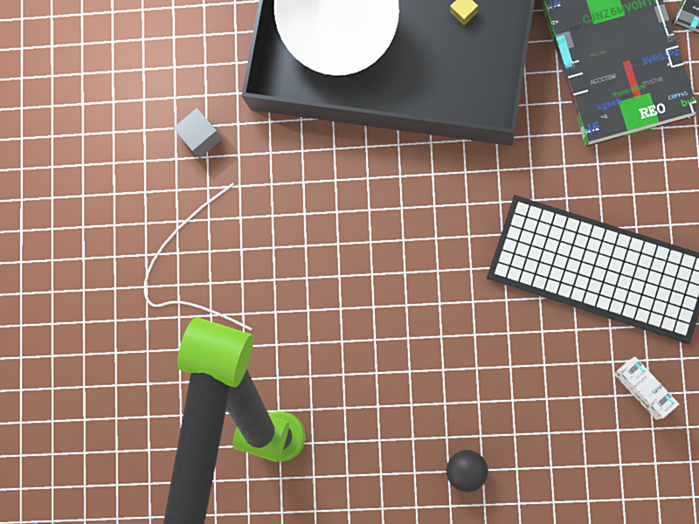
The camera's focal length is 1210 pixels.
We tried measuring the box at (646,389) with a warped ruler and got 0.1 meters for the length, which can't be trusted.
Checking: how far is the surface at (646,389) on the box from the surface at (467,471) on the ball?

0.27 meters

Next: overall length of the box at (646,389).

0.09 meters

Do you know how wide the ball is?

0.06 meters

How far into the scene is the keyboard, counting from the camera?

1.73 meters

